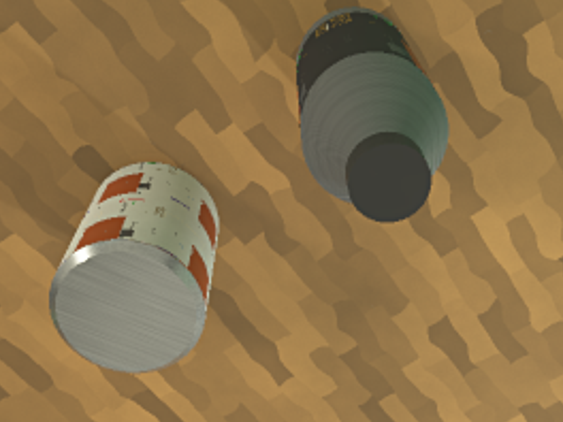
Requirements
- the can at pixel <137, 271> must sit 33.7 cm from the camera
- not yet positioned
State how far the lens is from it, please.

37.1 cm

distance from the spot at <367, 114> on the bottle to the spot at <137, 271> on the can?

13.3 cm

